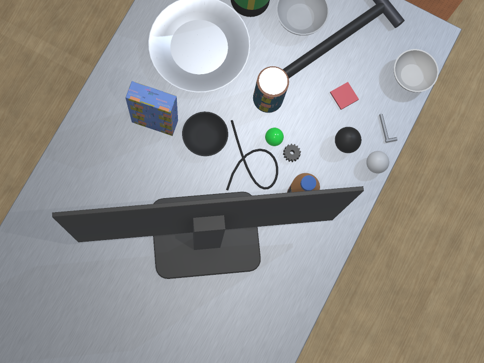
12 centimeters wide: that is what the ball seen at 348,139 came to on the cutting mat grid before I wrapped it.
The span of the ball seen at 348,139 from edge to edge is 12 centimeters.
